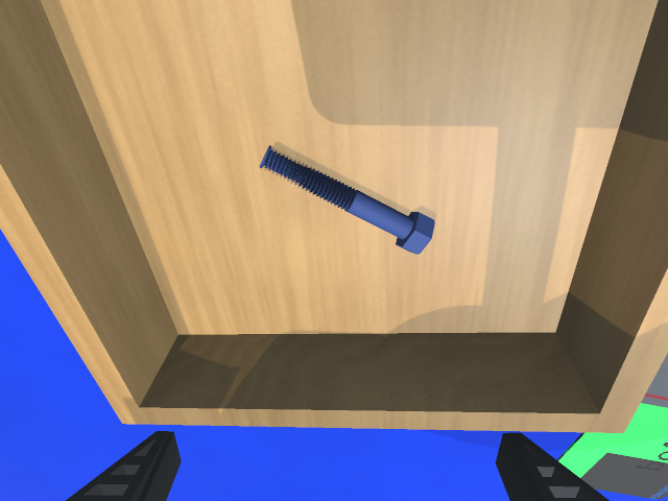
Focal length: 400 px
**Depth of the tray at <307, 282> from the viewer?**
11.7 cm

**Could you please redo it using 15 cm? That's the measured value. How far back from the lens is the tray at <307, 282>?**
15 cm

